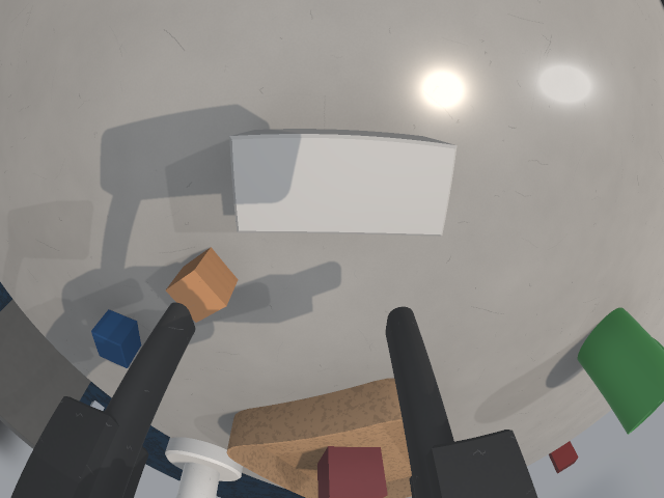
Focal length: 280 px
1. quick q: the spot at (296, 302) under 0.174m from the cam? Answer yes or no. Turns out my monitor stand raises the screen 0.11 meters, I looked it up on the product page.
yes
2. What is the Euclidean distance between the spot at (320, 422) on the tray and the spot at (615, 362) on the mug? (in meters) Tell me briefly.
Approximately 0.25m.
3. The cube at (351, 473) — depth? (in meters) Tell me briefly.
It's about 0.193m away.
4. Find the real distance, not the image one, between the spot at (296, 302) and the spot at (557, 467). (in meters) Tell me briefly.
Around 1.404m.
